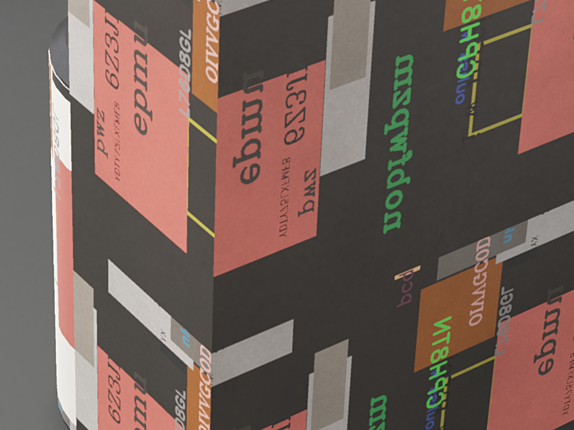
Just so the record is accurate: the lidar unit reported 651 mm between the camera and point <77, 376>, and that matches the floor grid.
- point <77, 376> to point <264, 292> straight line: 89 mm
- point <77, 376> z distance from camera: 651 mm
